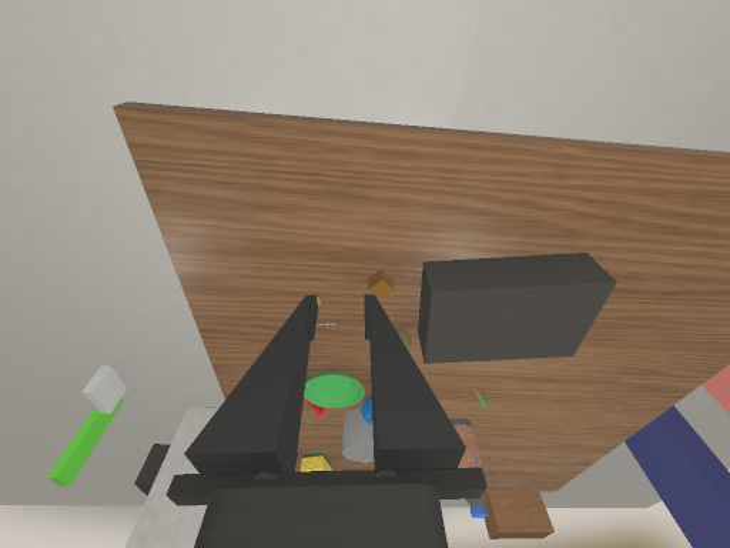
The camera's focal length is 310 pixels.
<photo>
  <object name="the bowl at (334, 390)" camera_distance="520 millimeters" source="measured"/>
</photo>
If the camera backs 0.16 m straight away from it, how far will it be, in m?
0.68 m

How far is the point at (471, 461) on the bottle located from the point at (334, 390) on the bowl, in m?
0.27 m

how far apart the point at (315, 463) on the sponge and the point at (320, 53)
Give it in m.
1.049 m

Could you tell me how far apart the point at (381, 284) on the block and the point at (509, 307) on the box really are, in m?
0.14 m

